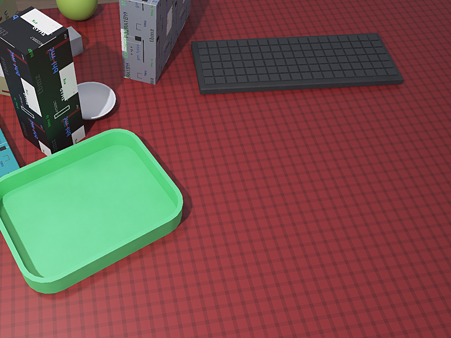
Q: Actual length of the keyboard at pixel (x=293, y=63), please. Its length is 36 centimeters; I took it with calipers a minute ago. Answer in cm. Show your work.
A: Physical size: about 36.0 cm, as given
No estimate is needed, so the answer is 36.0 cm.
